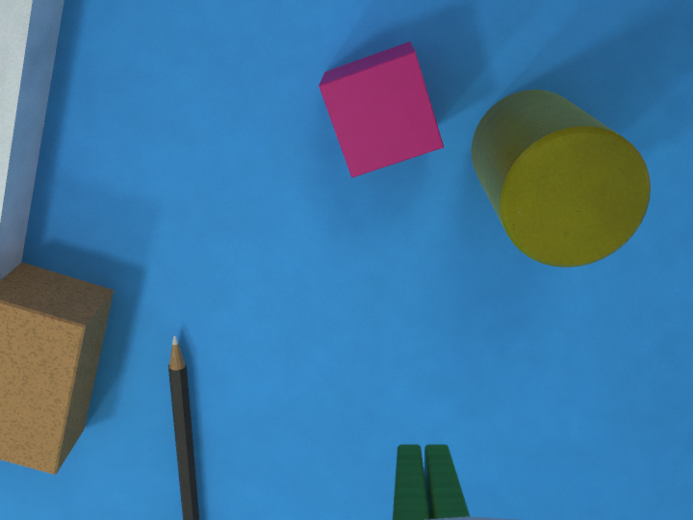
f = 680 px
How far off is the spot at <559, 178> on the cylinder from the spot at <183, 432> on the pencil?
7.5 inches
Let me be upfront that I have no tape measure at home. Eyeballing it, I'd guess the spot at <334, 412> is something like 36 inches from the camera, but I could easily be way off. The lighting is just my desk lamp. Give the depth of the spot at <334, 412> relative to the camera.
11.4 inches
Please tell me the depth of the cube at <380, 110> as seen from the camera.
8.2 inches
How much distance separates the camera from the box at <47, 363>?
9.8 inches
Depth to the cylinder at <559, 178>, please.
7.2 inches
